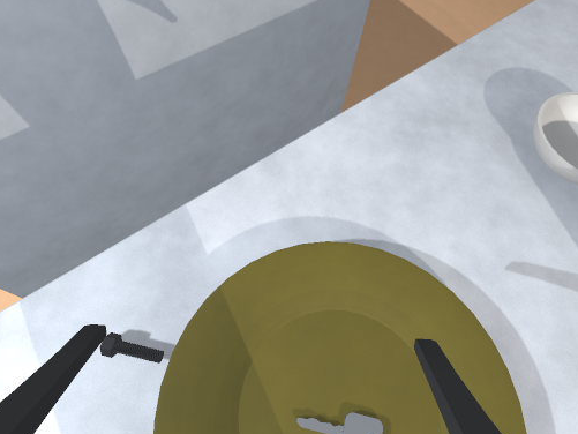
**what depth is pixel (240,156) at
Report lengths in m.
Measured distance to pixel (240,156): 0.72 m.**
0.72 m.

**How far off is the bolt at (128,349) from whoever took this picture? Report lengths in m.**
About 0.182 m.

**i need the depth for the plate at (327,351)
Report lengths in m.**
About 0.192 m.

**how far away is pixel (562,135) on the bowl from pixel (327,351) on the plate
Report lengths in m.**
About 0.235 m.

